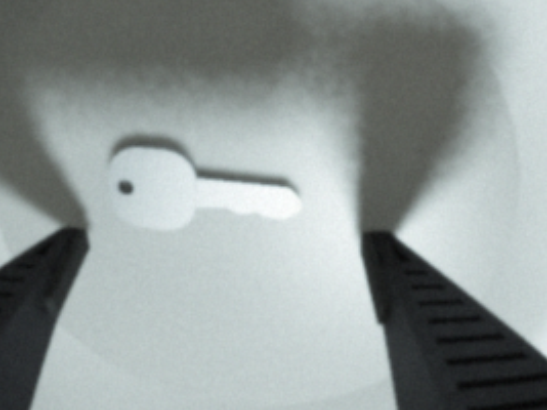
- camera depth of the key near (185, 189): 110 millimetres
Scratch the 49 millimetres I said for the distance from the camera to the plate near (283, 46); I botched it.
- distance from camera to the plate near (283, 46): 97 millimetres
